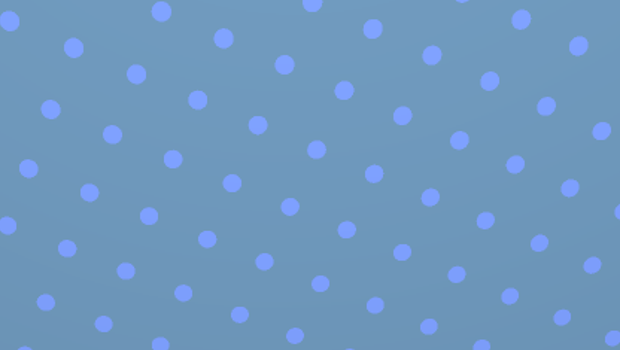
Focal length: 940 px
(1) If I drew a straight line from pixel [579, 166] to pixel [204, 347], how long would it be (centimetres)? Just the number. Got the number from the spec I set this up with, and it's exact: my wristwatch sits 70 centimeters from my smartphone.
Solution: 11.6
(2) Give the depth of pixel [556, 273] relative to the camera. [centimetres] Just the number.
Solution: 27.3
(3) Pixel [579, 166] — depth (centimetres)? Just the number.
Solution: 26.5
